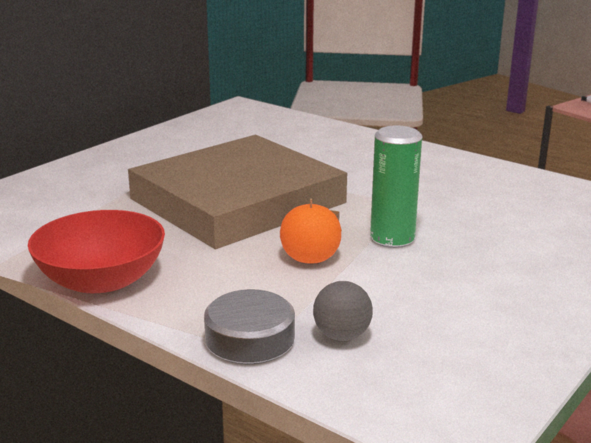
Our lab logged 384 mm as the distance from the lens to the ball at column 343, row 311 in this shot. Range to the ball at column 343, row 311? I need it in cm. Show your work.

Depth = 38.4 cm (given)
So the depth is 38.4 cm.
